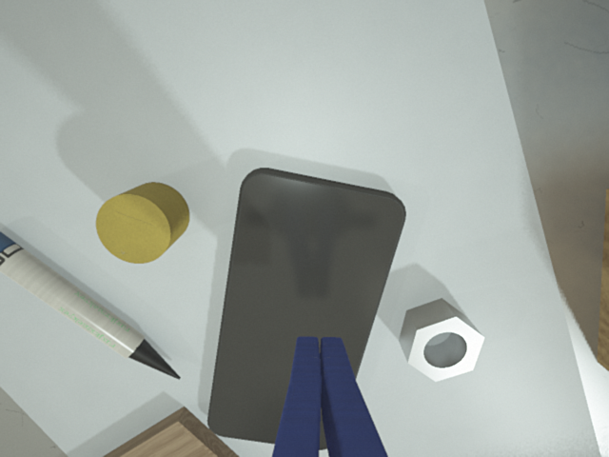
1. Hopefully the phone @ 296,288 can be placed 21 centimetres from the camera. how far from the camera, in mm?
157
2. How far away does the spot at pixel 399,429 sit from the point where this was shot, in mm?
197
